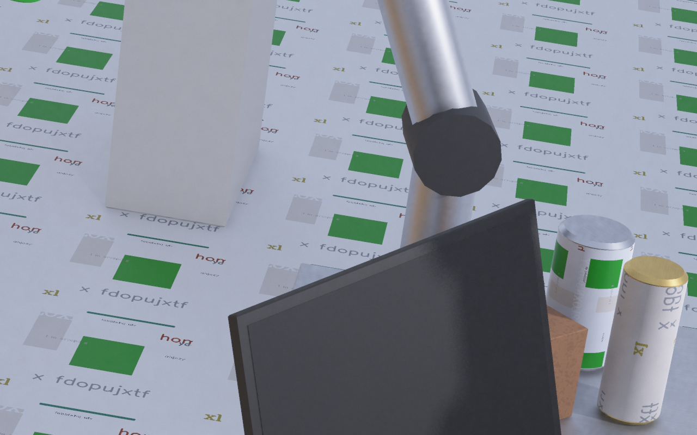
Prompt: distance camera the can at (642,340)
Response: ~1.86 m

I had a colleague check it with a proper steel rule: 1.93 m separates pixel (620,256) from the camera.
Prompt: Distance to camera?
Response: 1.93 m

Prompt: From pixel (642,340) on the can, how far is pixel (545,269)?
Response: ~2.43 m

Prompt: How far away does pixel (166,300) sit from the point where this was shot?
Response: ~3.95 m

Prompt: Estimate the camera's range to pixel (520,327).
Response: ~1.75 m

